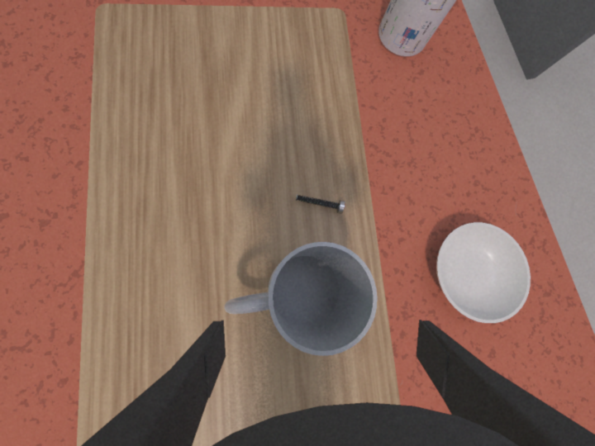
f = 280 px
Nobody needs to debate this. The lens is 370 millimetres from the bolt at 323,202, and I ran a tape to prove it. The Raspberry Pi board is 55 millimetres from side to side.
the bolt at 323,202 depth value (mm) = 370
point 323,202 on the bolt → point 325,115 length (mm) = 134
